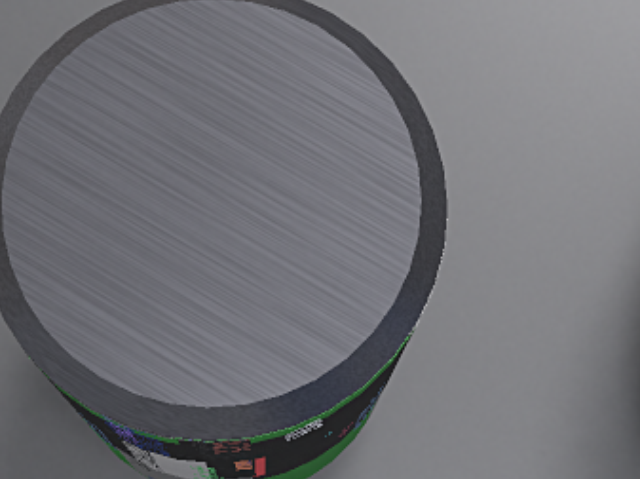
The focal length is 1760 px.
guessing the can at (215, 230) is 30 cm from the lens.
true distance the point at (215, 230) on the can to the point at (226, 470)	6 cm
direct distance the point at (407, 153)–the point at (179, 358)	4 cm
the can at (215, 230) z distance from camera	24 cm
